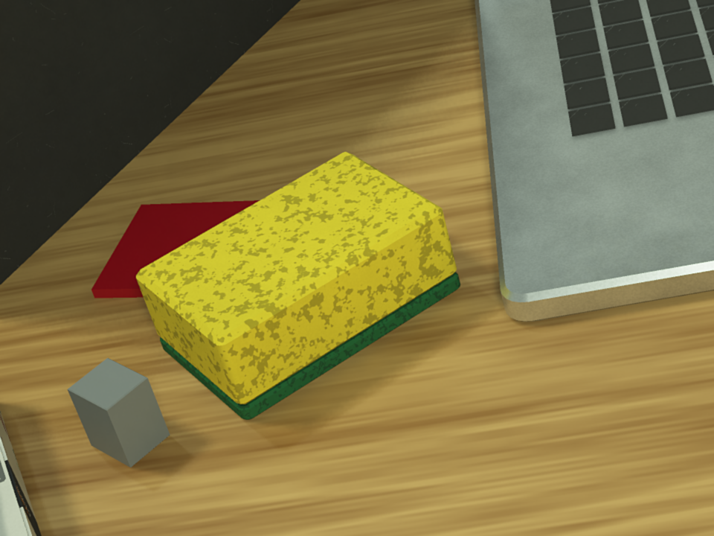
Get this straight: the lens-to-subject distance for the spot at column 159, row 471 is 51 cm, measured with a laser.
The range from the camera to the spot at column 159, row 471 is 51 cm.
